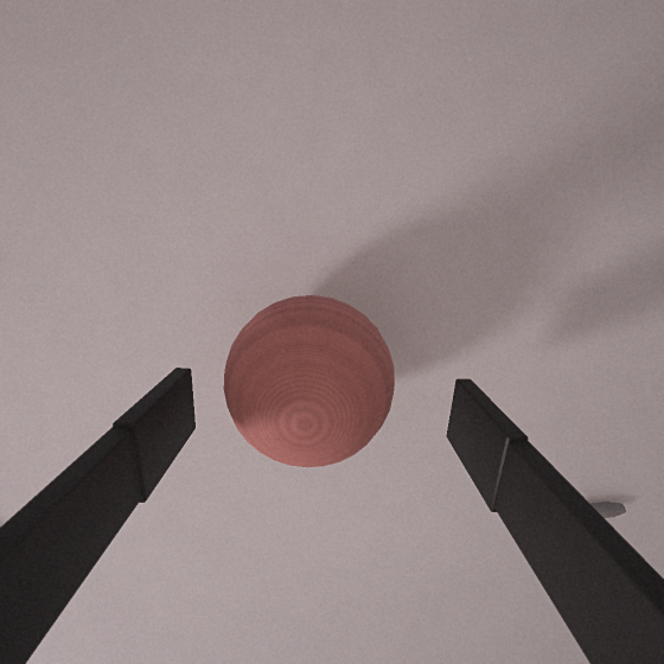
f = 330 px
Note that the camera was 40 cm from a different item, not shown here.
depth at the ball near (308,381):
10 cm
